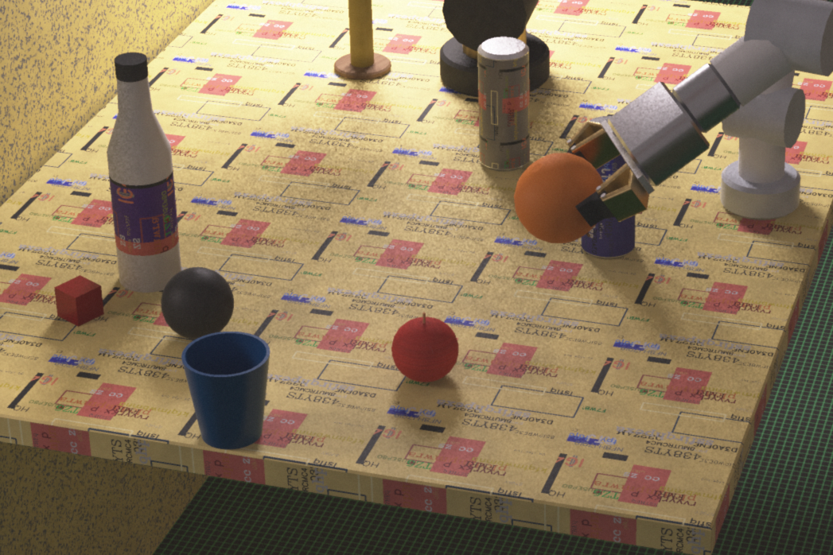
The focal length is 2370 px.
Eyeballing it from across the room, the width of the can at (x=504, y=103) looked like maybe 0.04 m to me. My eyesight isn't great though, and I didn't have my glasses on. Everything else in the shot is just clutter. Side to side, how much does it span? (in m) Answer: 0.05
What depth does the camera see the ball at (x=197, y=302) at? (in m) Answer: 2.14
